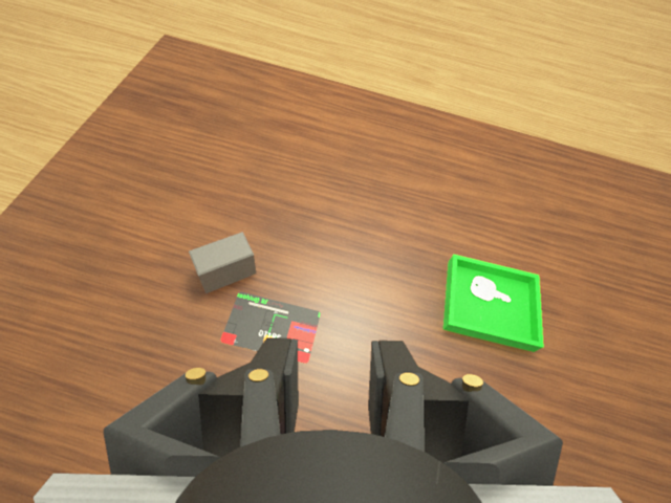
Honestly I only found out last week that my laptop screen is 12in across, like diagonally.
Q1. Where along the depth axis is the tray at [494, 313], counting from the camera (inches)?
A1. Approx. 16.4in.

